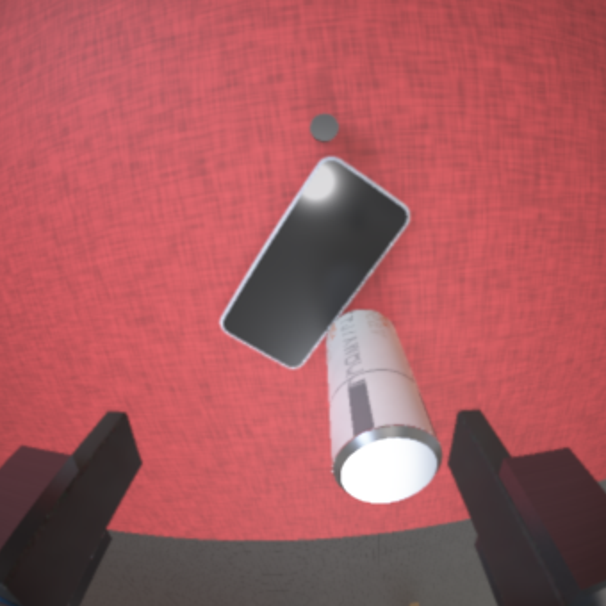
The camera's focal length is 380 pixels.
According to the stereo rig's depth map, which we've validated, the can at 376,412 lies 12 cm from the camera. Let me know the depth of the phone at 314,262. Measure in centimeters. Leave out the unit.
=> 18.7
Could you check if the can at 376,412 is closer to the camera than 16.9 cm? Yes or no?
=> yes
